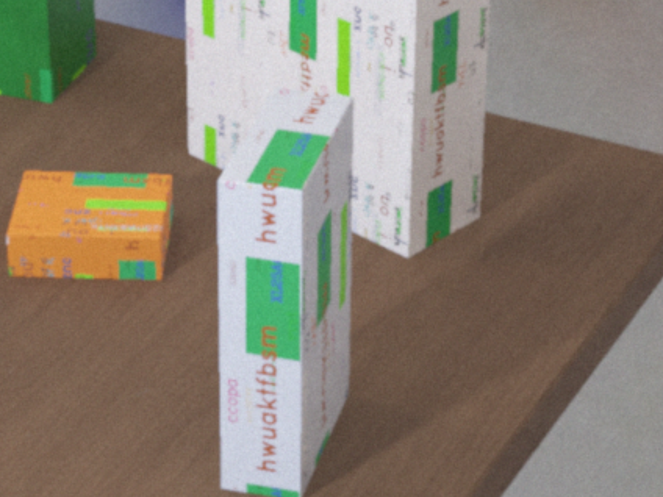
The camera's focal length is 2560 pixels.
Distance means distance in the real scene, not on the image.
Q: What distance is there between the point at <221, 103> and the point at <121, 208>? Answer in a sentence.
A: The 3D distance between the point at <221, 103> and the point at <121, 208> comes to 11 centimeters.
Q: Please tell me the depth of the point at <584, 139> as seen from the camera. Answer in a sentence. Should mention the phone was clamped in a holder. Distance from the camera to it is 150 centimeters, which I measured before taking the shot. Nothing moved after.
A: The depth of the point at <584, 139> is 150 centimeters.
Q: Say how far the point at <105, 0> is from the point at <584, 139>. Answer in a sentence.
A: A string stretched from the point at <105, 0> to the point at <584, 139> would measure 225 centimeters.
